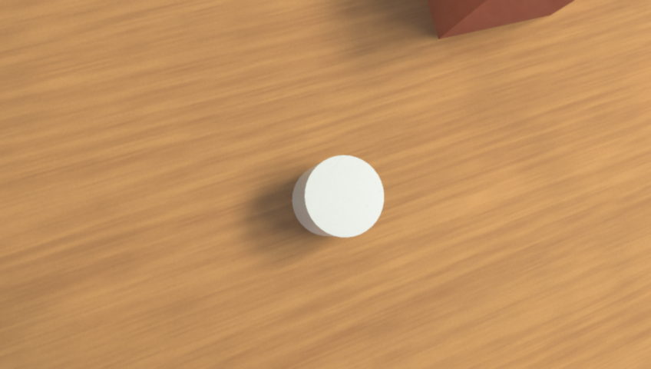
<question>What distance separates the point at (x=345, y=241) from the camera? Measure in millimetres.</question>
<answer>185 millimeters</answer>
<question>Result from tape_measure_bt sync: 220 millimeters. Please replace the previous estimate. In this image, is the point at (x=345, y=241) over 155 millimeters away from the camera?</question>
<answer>yes</answer>
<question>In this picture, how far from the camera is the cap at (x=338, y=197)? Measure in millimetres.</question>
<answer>191 millimeters</answer>
